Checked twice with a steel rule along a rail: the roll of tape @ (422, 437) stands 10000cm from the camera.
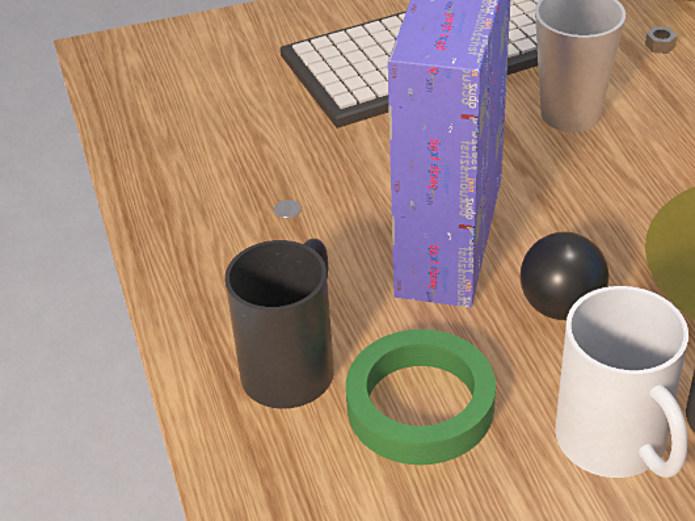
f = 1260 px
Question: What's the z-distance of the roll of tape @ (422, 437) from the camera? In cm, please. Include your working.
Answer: 10000cm can't be right, so I'll go by the picture.
Actual size ≈ 10.3 cm
Edges: (346, 396), (495, 396)
Size in the image = 495 − 346 = 149 px
Depth = focal length × actual size ÷ size in the image = 1260 × 10.3 ÷ 149 = 87.1 cm
